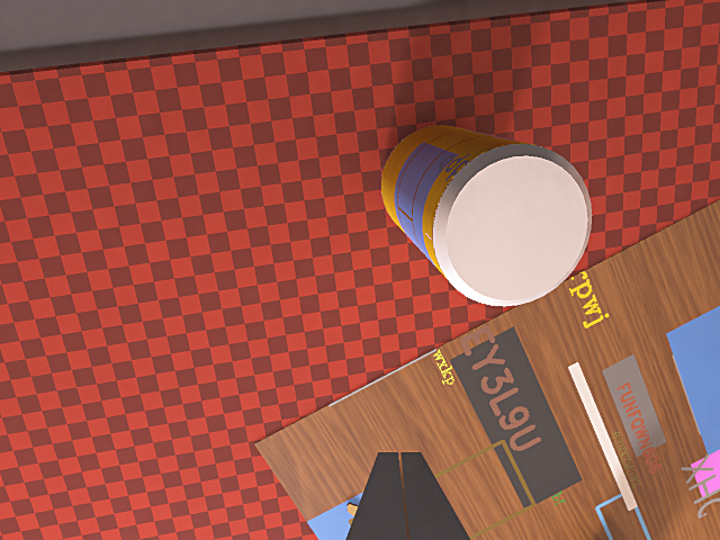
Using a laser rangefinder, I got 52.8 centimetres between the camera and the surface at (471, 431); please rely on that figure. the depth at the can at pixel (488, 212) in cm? Approximately 30.1 centimetres.
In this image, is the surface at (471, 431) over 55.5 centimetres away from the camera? Nope.
